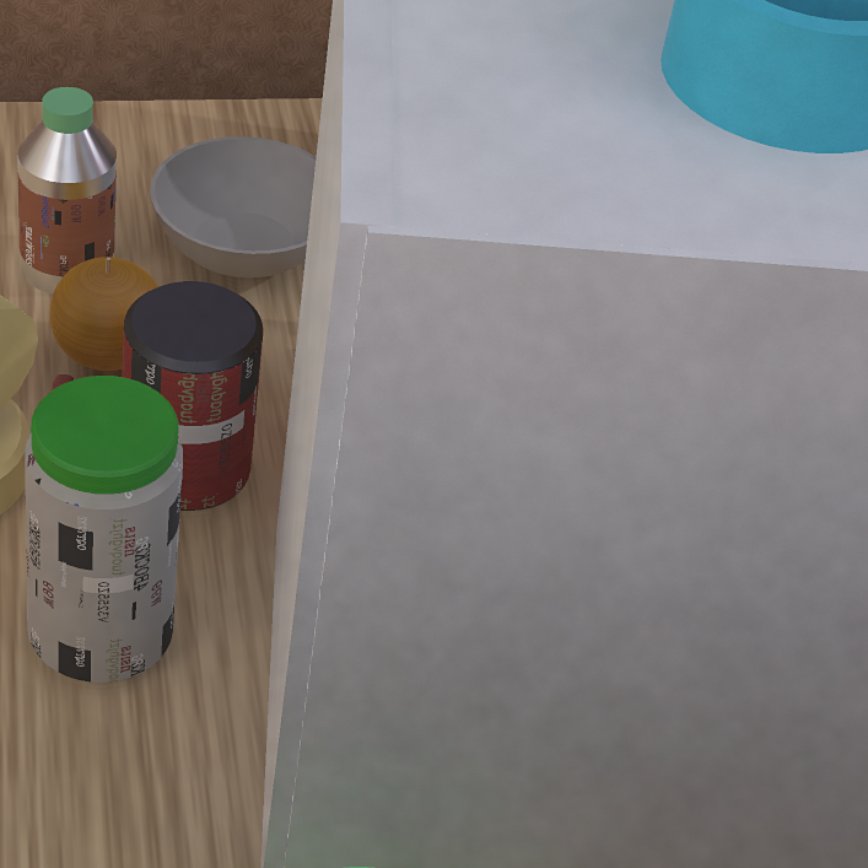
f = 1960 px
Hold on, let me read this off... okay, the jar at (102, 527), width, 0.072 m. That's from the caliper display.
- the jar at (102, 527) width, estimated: 0.072 m
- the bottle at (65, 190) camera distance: 1.159 m
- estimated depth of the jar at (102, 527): 0.904 m
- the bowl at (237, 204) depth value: 1.278 m
